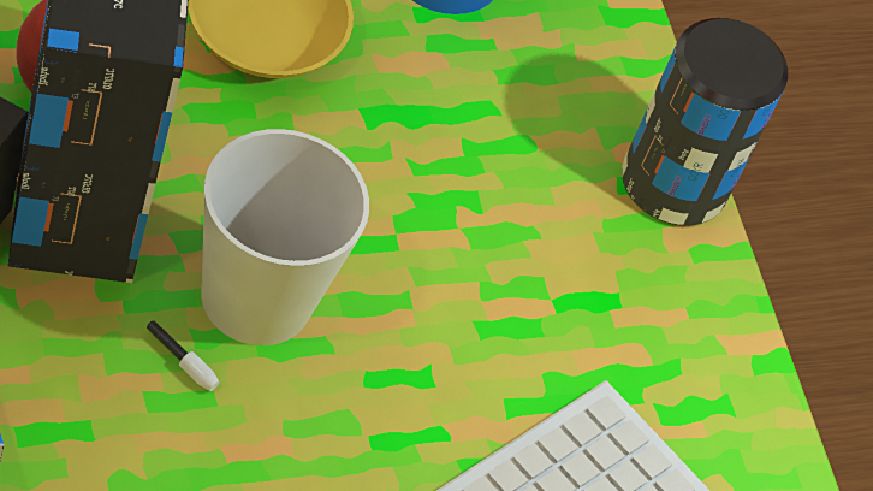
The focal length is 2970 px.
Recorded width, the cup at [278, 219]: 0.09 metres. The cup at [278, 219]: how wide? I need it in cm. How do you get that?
Real size ~ 9.0 cm (given)
Answer: 9.0 cm
